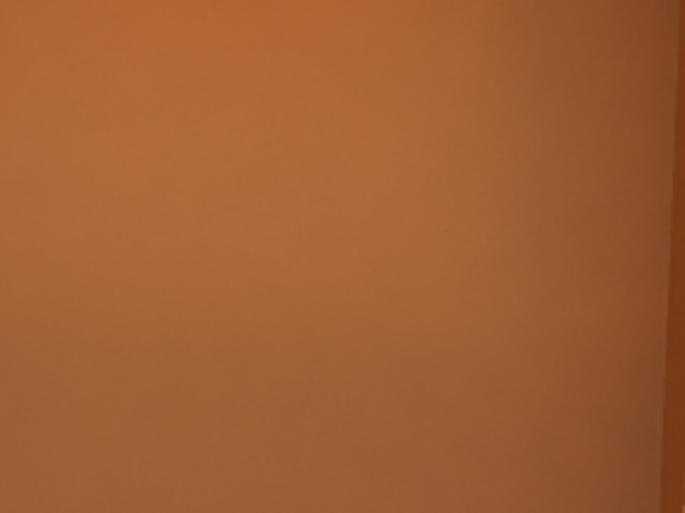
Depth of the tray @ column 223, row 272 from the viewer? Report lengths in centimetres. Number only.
64.5

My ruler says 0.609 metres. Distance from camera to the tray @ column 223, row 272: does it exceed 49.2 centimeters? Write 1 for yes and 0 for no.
1

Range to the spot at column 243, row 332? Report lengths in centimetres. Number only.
60.5

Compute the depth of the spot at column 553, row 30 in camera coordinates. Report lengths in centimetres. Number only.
62.8

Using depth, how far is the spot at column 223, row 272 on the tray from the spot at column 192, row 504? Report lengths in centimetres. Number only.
4.3

